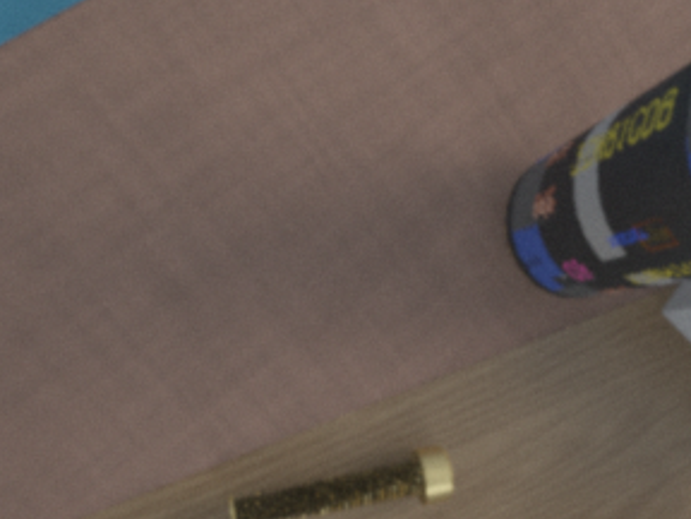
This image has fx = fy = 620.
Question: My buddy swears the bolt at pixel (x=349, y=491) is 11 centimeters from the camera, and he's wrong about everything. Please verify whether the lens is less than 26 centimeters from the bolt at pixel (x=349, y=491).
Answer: yes

